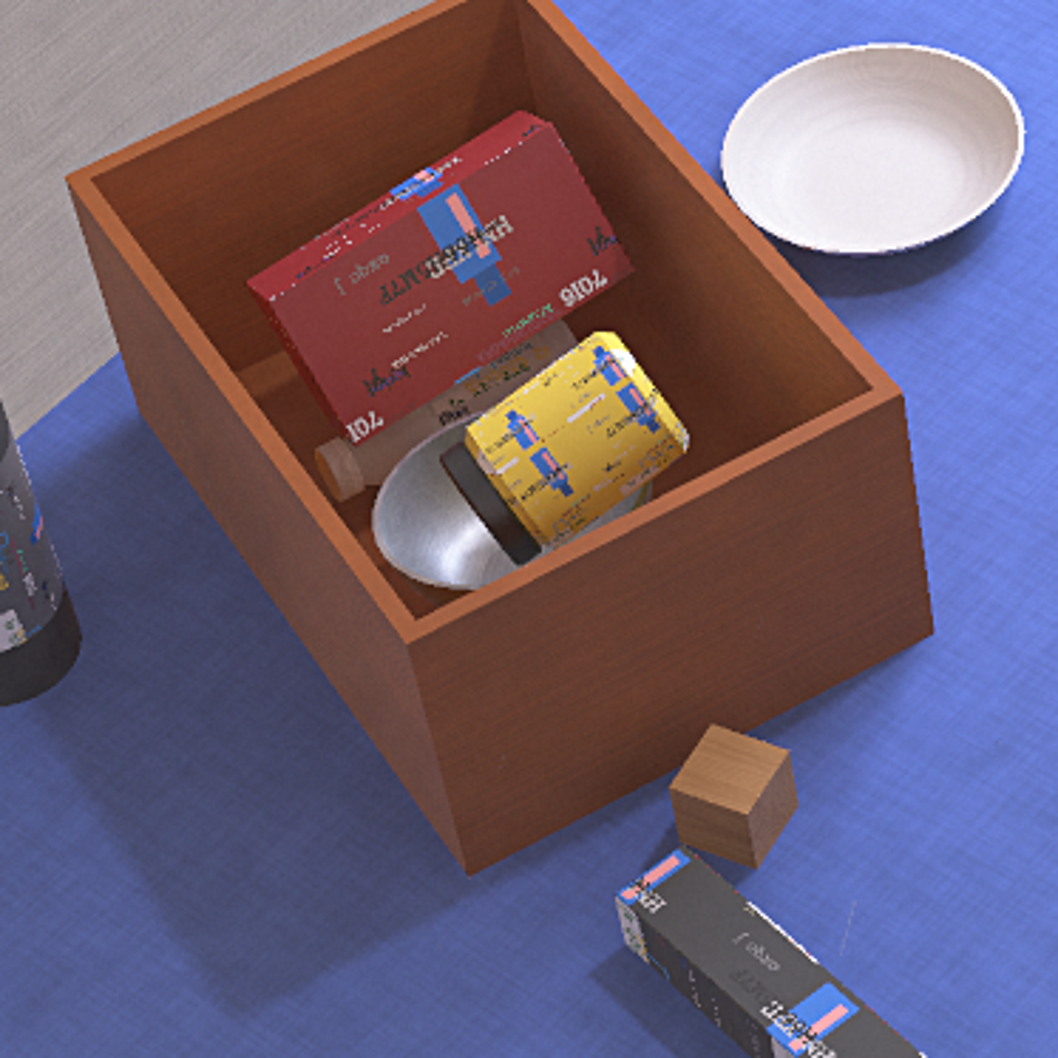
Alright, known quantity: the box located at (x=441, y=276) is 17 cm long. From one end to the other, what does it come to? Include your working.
Actual span ≈ 17.0 cm (as stated)
No estimate is needed, so the answer is 17.0 cm.
